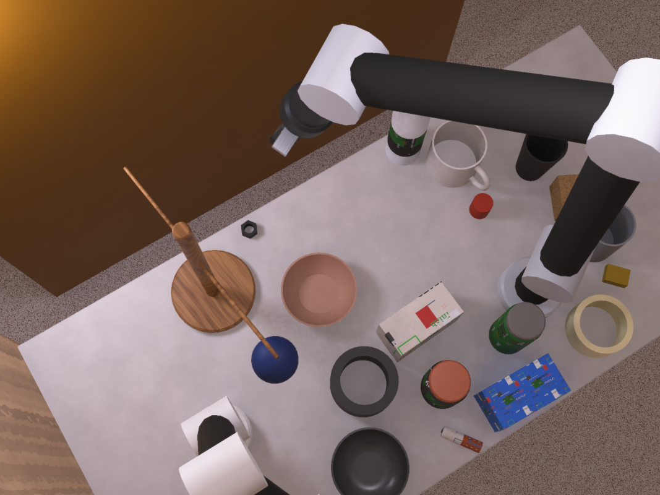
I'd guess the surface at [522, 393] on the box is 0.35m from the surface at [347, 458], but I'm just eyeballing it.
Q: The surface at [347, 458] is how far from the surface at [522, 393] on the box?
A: 0.29m or so.
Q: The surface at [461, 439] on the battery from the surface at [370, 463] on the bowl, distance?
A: I get 0.15m.
